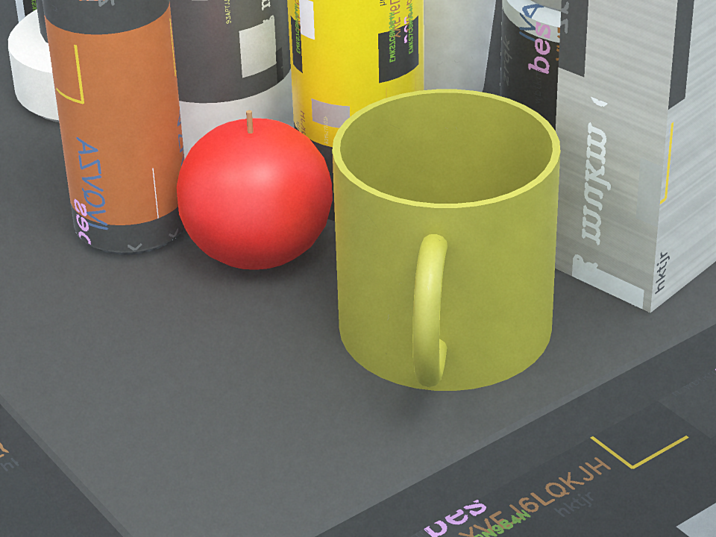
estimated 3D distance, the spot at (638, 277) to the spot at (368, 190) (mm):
140
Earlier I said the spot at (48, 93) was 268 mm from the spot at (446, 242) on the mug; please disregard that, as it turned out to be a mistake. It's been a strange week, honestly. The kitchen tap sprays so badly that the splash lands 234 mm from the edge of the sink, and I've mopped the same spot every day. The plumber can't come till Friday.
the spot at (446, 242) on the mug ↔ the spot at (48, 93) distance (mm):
293
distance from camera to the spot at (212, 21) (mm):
813
